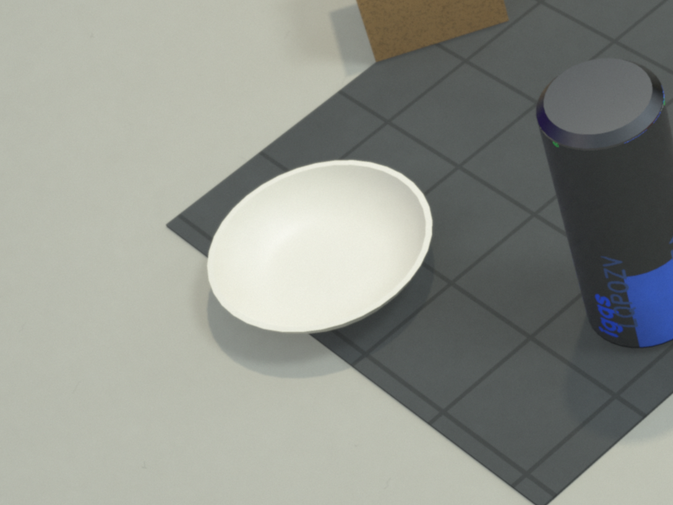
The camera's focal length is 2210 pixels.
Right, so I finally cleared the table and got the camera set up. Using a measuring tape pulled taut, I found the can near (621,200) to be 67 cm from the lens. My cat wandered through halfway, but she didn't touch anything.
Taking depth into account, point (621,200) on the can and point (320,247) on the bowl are 15 cm apart.
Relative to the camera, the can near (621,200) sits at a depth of 67 cm.
